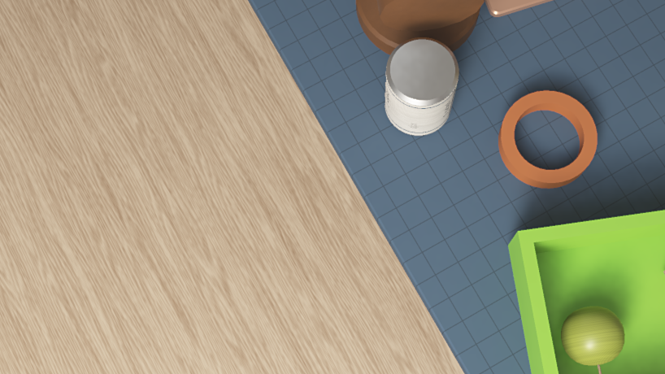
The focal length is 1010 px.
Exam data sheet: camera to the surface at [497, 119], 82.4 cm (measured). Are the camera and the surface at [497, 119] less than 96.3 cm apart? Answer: yes
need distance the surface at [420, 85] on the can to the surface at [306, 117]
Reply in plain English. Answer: It comes to 63.9 cm.
